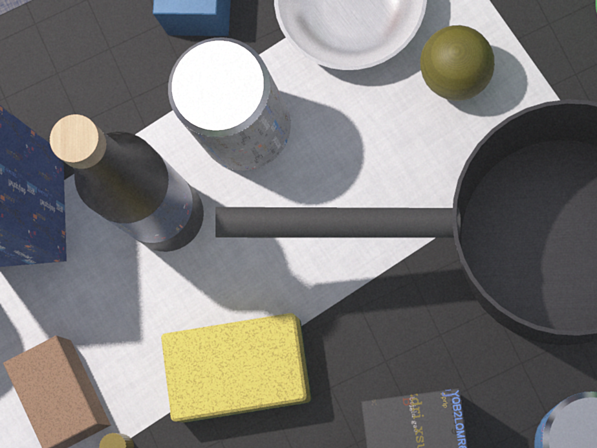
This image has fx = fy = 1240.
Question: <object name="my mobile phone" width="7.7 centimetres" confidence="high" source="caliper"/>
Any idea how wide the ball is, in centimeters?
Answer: about 5.6 centimetres

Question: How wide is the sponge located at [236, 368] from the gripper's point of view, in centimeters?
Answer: about 6.9 centimetres

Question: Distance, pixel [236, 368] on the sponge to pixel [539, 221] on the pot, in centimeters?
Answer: about 25.9 centimetres

